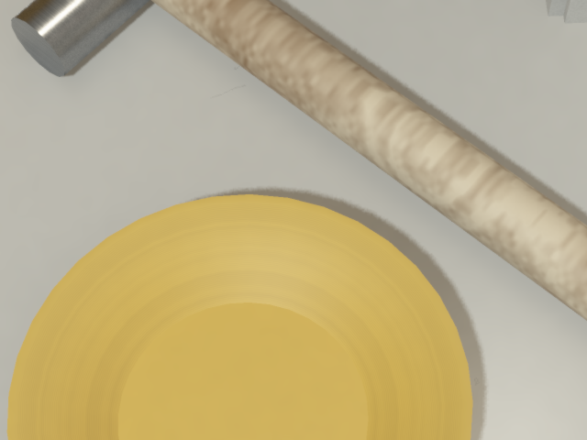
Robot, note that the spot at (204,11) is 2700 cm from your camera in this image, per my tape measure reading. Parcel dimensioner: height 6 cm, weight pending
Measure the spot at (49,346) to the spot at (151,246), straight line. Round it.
I get 5 cm.

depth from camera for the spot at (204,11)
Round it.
Roughly 48 cm. The 2700 cm figure must have the wrong number or unit.

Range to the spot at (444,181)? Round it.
45 cm from the camera.

